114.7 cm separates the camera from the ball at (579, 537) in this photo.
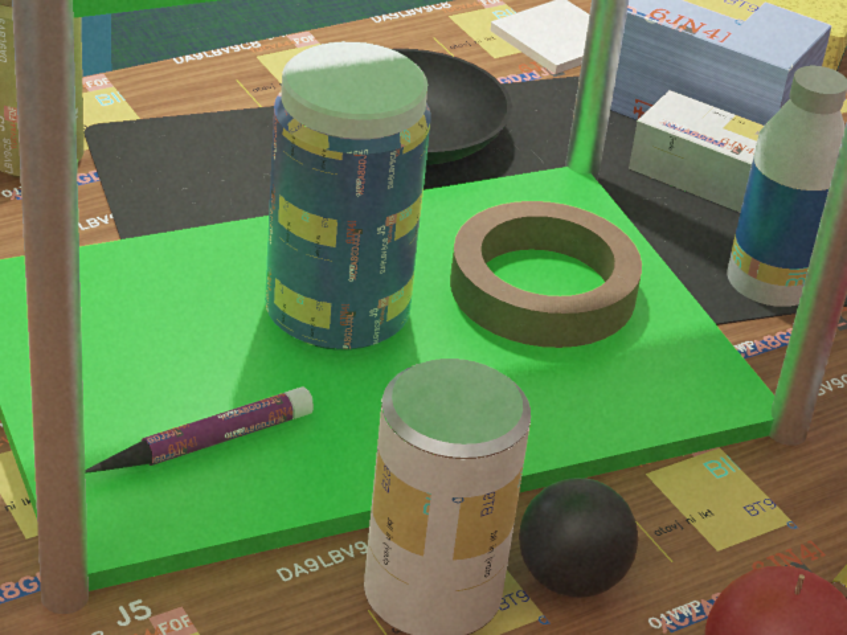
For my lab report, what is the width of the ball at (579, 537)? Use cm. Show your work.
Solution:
Depth ≈ 114.7 cm (given)
Edges: (519, 537), (637, 537)
Size in the image = 637 - 519 = 118 px
Focal length ≈ 1920 px
Physical size = depth · size in the image / focal length = 114.7 · 118 / 1920 = 7.0 cm
